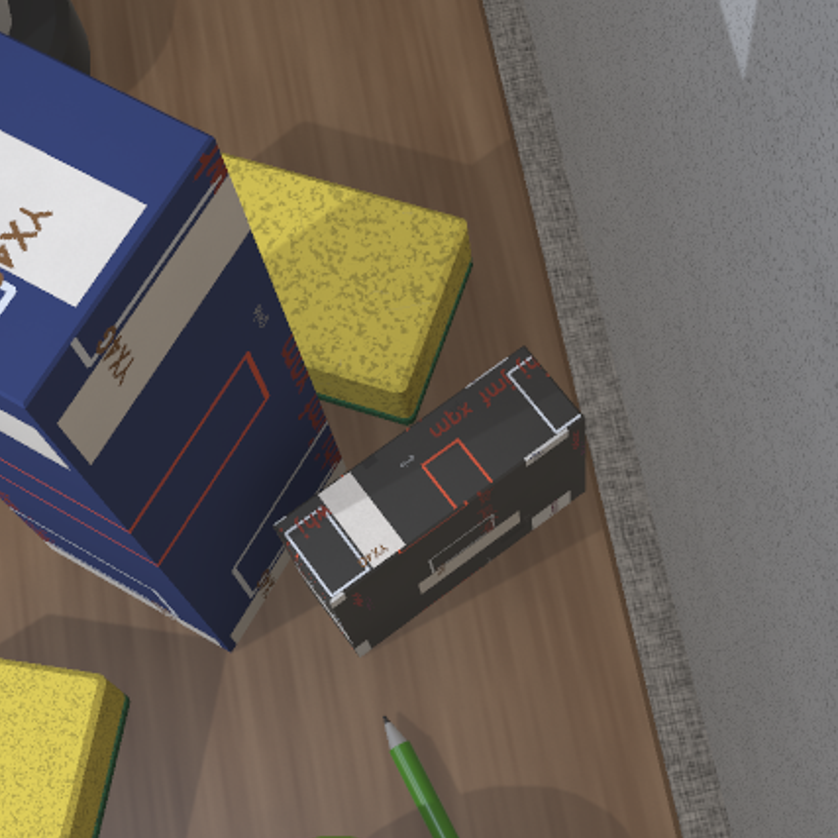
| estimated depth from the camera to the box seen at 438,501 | 49.2 centimetres |
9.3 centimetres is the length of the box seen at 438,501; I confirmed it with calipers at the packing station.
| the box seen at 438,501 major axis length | 9.3 centimetres |
